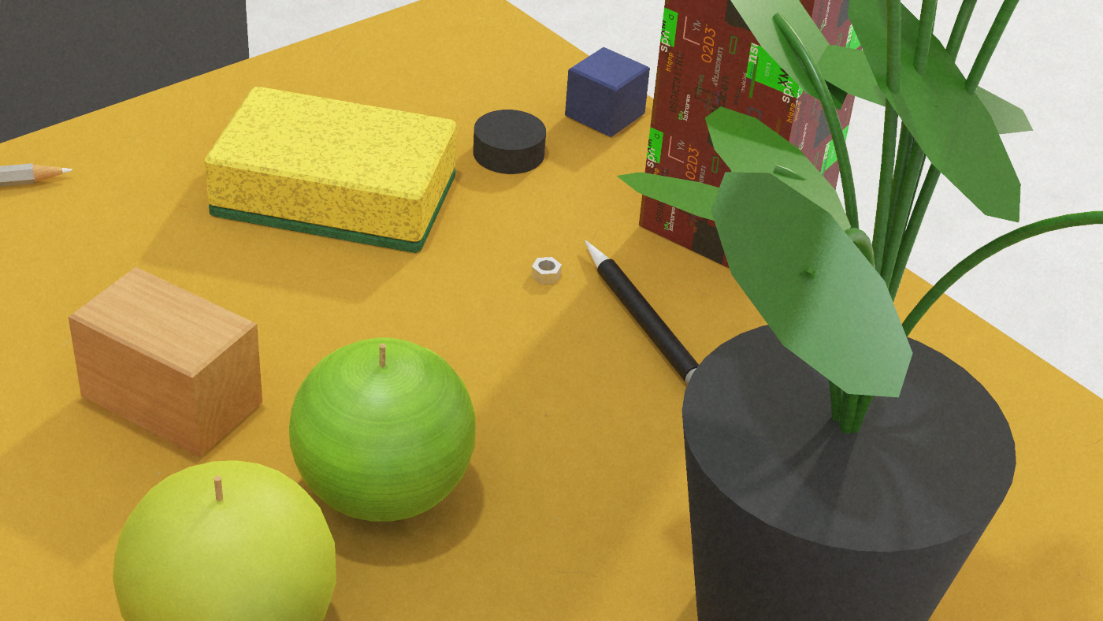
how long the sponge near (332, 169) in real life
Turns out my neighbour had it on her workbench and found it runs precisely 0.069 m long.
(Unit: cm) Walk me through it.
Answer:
Physical span ≈ 6.9 cm (your figure)
No estimate is needed, so the answer is 6.9 cm.
